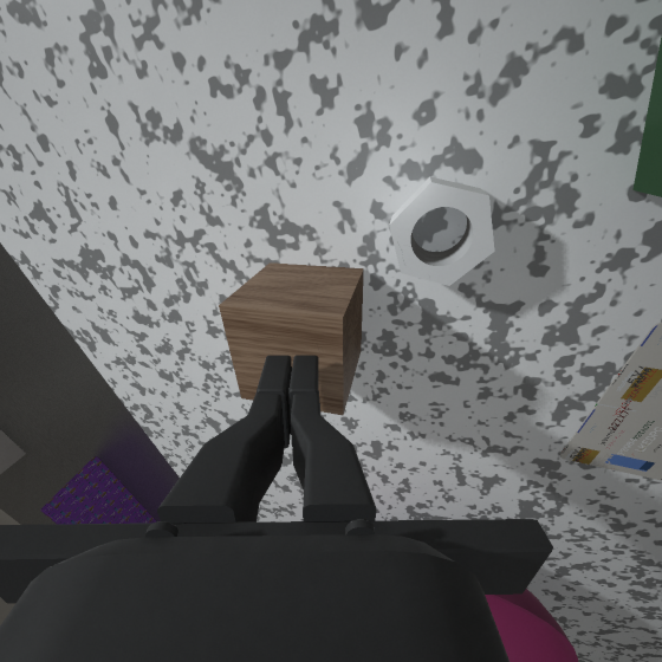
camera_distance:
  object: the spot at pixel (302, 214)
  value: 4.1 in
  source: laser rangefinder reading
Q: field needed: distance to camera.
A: 4.1 in.
